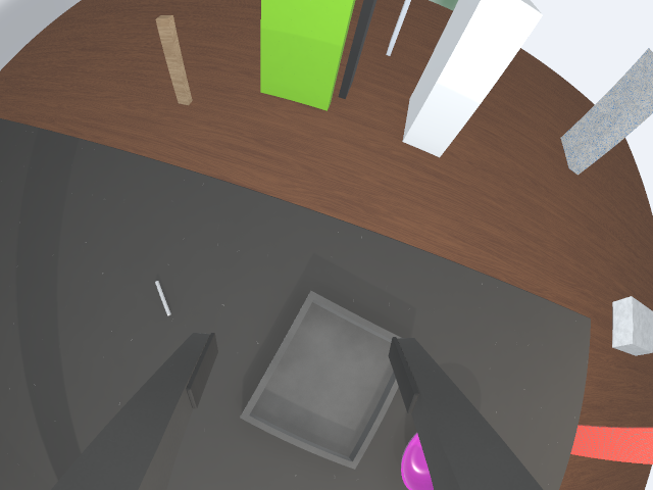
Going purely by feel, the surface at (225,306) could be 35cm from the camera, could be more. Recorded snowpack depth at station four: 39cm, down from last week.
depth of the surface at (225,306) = 33cm.
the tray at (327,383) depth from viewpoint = 32cm.
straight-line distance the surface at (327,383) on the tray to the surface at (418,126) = 160cm.
